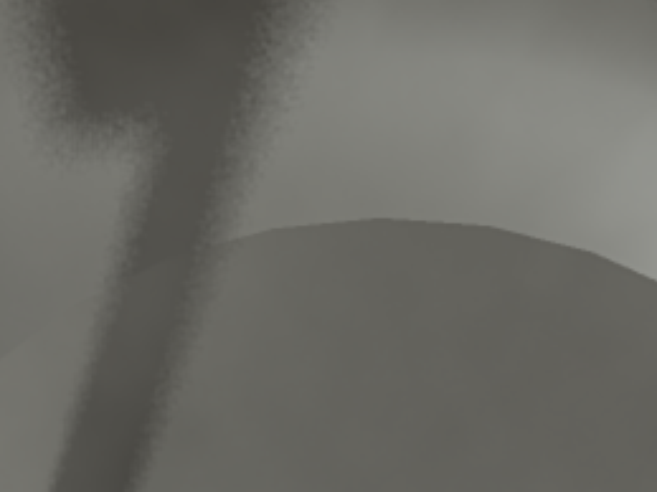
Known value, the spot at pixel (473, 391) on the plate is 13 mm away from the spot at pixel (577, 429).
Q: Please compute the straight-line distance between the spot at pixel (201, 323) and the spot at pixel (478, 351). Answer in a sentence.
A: As the crow flies, the spot at pixel (201, 323) to the spot at pixel (478, 351) is 32 mm.
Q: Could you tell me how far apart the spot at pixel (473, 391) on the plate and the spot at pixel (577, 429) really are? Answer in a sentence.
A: Going straight from the spot at pixel (473, 391) on the plate to the spot at pixel (577, 429) covers 13 mm.
